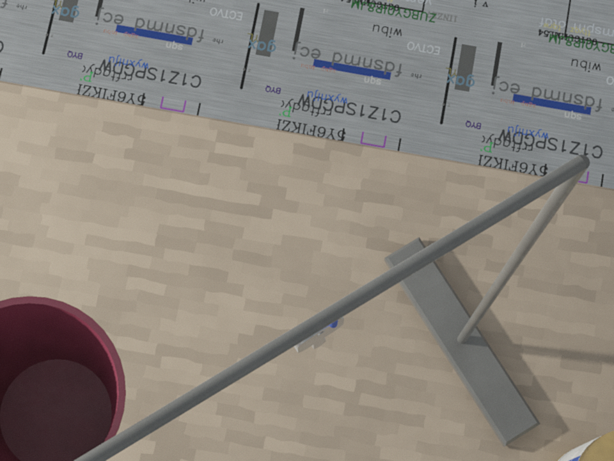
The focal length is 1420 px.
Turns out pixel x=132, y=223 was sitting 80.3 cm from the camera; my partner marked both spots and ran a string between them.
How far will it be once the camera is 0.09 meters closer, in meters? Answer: That comes to 0.713 meters.
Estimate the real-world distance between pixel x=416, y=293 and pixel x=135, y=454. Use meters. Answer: Straight line: 0.176 meters.
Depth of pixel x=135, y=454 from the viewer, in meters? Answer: It's 0.772 meters away.
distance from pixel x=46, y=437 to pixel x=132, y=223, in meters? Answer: I get 0.321 meters.
